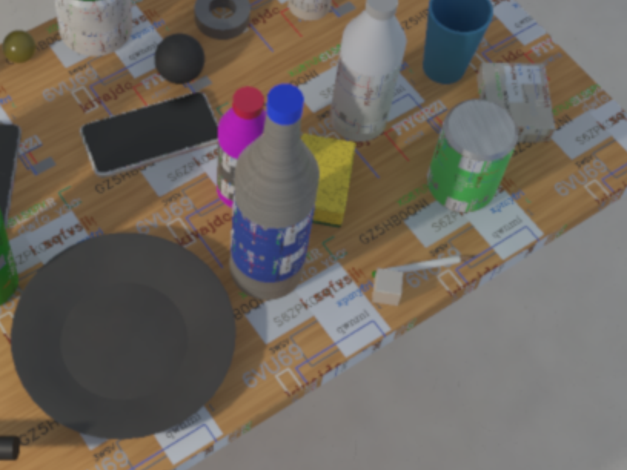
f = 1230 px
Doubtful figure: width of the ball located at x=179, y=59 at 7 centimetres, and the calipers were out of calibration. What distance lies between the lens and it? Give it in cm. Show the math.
Real span ≈ 5.4 cm
Edges: (154, 59), (203, 59)
Apparent span = 203 - 154 = 49 px
Distance from the camera = focal length × real span / apparent span = 1230 × 5.4 / 49 = 135.6 cm
